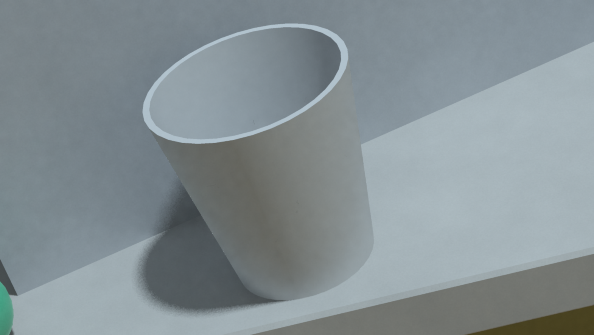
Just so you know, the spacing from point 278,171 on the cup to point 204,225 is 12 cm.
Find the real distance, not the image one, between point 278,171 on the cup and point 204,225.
12 cm.
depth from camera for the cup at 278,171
About 63.6 cm.
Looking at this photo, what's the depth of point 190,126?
About 69.2 cm.
